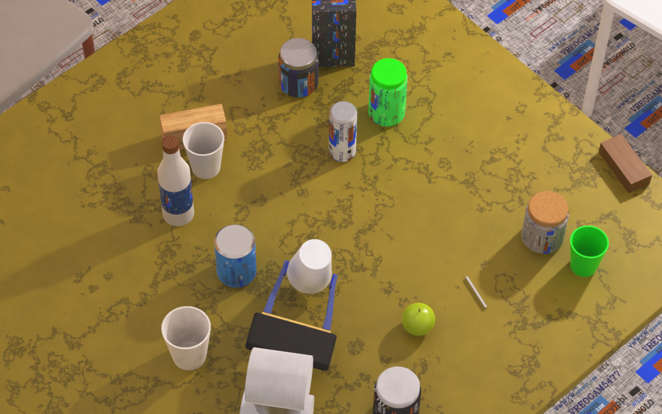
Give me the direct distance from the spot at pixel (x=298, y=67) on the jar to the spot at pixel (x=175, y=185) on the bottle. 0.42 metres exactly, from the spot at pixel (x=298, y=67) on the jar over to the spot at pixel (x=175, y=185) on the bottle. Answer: I get 0.42 metres.
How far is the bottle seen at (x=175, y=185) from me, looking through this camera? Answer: The camera is 3.55 metres from the bottle seen at (x=175, y=185).
